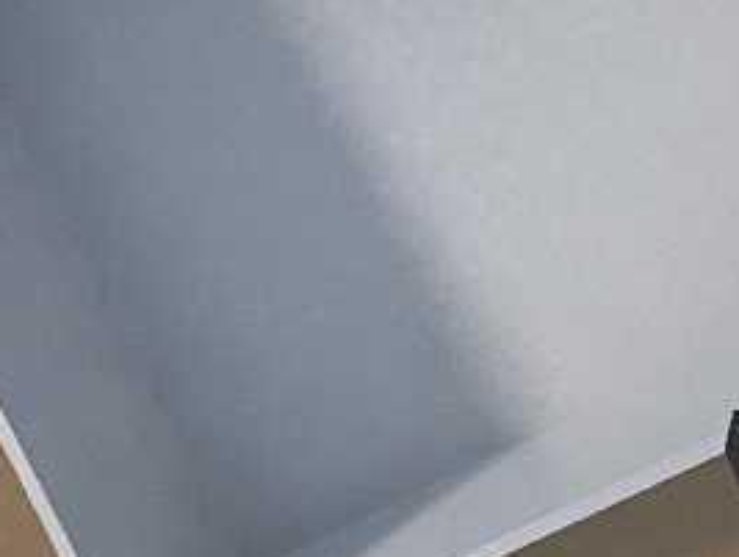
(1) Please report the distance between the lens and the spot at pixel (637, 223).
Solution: 27.7 cm
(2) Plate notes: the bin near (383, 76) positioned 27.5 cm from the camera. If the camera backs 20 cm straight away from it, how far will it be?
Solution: 47.5 cm
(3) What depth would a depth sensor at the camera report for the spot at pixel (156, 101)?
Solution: 28.4 cm
